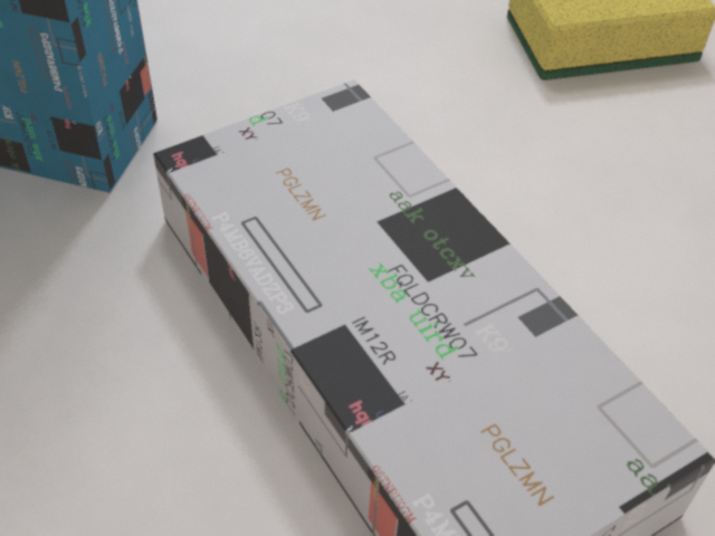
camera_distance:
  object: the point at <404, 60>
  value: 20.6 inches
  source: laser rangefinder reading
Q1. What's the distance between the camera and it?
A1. 20.6 inches.

